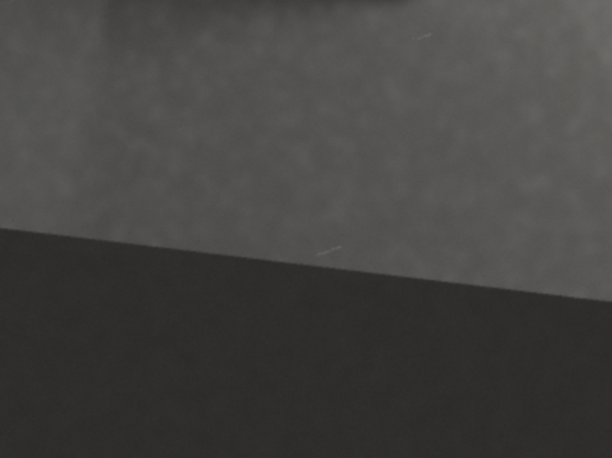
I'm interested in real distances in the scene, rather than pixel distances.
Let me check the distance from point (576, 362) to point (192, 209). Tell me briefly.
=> The straight-line distance between point (576, 362) and point (192, 209) is 3 in.
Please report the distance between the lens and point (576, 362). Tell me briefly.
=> The camera sees point (576, 362) at a depth of 14 in.
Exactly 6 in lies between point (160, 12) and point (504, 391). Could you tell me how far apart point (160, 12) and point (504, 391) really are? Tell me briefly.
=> Going straight from point (160, 12) to point (504, 391) covers 6 in.
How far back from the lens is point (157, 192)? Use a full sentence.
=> Relative to the camera, point (157, 192) sits at a depth of 15 in.
